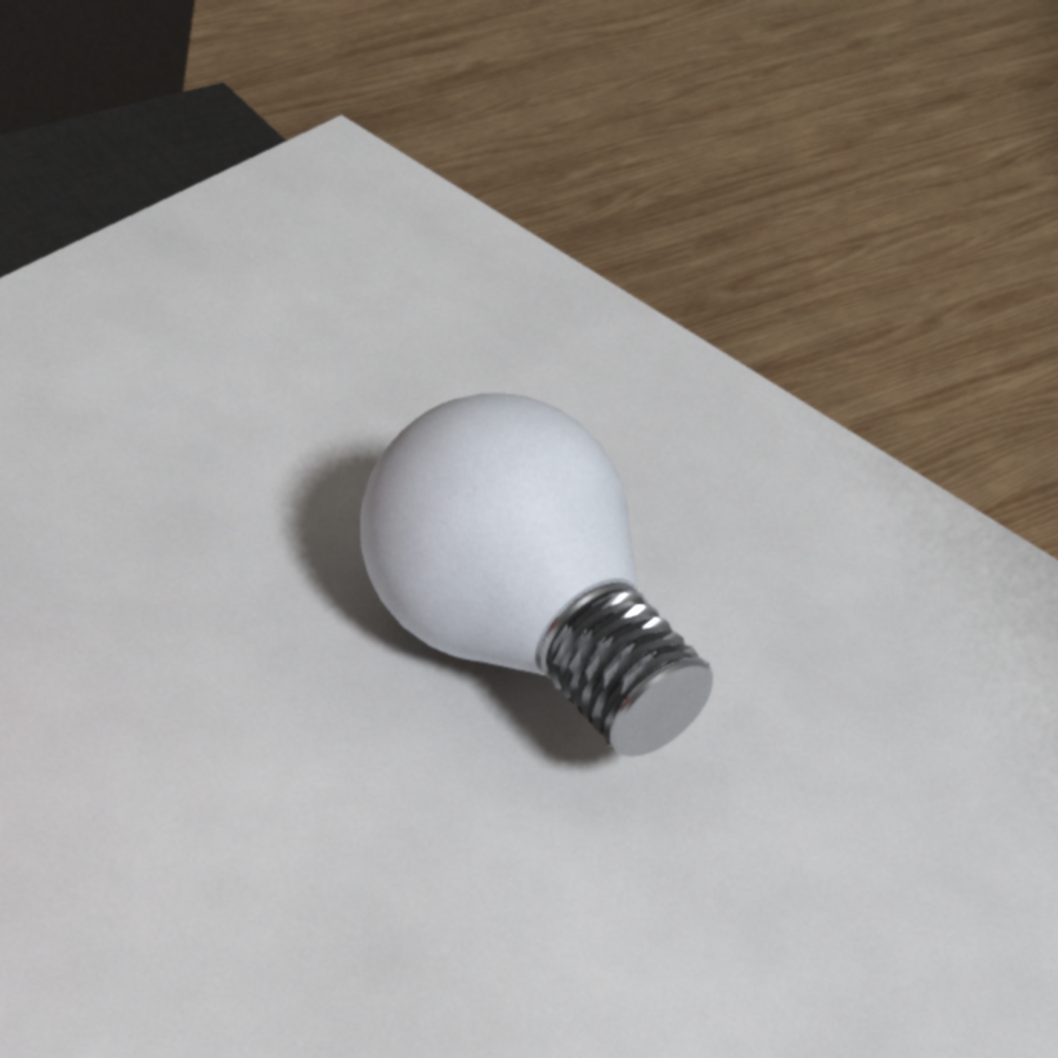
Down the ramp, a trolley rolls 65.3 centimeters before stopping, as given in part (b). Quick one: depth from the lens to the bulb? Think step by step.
Real size ≈ 4.8 cm
Opposite edges: (495, 663), (610, 460)
Apparent size = √((610 - 495)² + (663 - 460)²) = 233 px
Focal length ≈ 2590 px
Distance from the camera = focal length · real size / apparent size = 2590 · 4.8 / 233 = 53.4 cm
